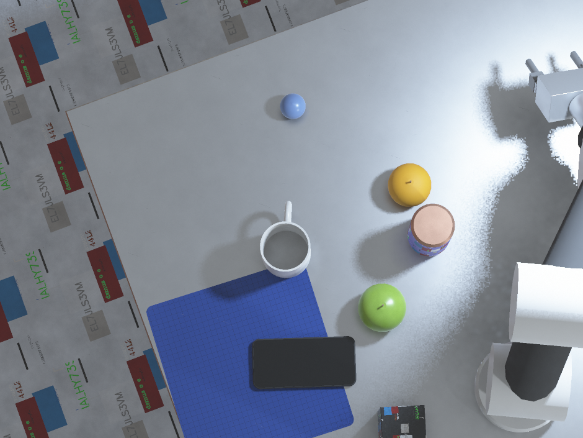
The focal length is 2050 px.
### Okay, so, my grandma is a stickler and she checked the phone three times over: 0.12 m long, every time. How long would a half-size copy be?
0.06 m

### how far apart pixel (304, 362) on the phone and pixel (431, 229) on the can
Approximately 0.22 m

